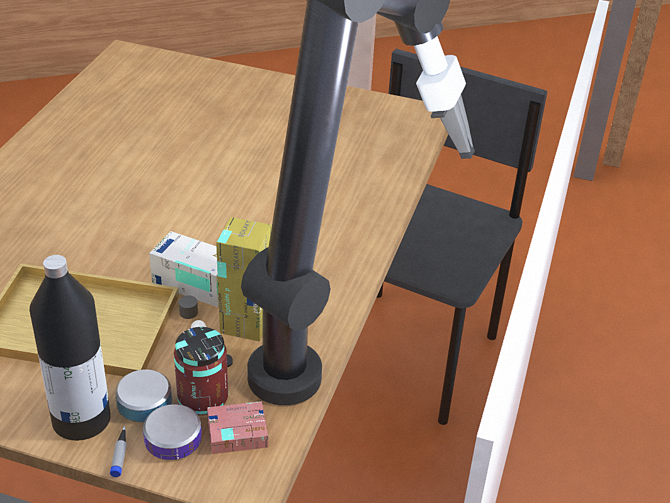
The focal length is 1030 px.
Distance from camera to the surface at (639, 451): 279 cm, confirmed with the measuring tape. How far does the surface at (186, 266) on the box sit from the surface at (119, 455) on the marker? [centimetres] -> 37 cm.
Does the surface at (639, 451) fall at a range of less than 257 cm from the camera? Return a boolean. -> False
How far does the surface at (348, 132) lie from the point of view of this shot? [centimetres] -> 223 cm.
